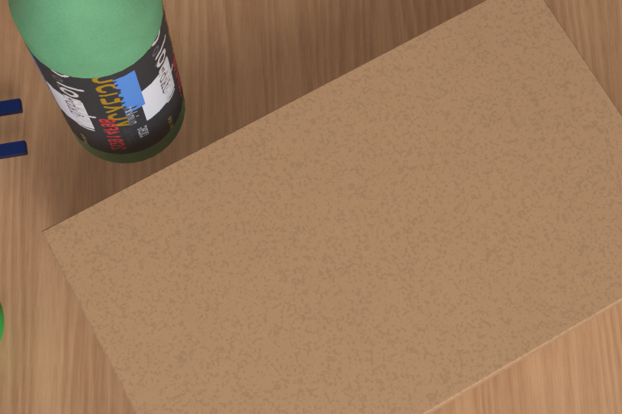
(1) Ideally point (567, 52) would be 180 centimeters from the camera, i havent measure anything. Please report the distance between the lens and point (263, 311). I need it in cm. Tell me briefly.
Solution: Around 49.6 centimeters.
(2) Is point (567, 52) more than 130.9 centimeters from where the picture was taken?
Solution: No
